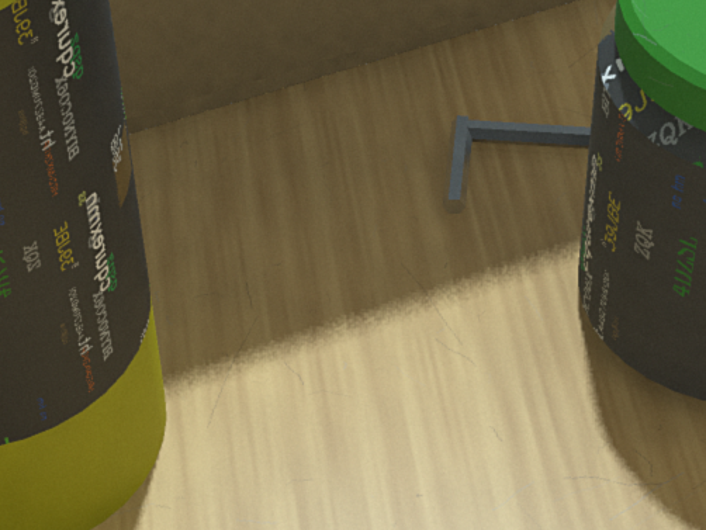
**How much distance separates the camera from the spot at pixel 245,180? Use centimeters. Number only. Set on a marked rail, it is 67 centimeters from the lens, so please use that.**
67

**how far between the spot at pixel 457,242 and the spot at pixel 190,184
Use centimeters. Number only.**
9.5

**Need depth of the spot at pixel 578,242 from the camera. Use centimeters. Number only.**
64.7

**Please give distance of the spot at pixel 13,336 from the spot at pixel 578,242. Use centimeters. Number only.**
21.9

